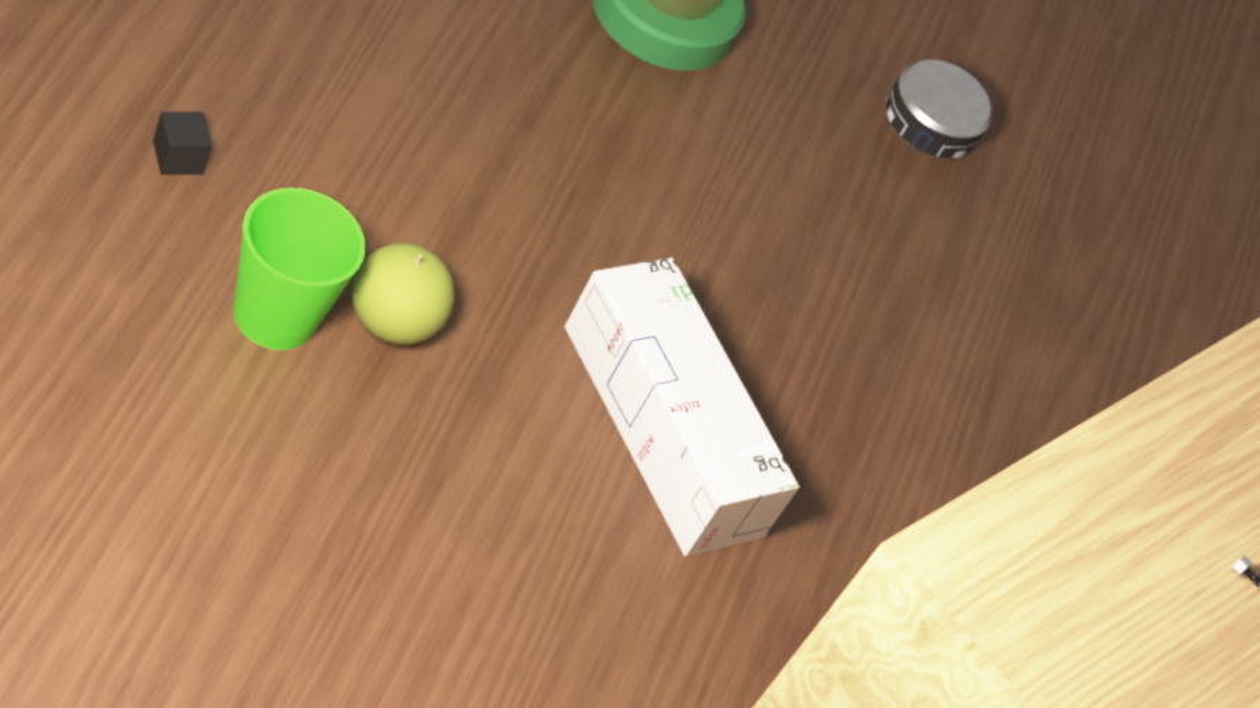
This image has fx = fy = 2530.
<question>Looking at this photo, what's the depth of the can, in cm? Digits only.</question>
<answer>209</answer>
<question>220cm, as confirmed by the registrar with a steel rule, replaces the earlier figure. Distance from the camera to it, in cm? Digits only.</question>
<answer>220</answer>
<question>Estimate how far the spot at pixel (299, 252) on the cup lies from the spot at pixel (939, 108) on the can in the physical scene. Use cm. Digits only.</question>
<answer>64</answer>
